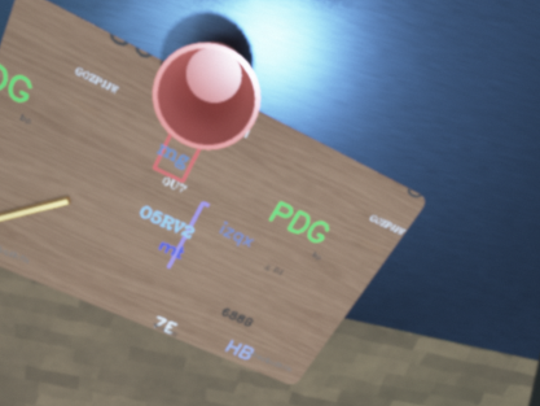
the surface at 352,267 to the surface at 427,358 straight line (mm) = 1012
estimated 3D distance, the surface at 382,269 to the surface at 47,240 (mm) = 308
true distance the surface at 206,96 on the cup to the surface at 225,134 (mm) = 68
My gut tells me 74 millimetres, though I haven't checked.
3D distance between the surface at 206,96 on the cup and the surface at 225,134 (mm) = 68
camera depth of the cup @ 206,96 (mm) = 429
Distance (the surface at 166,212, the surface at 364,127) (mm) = 185
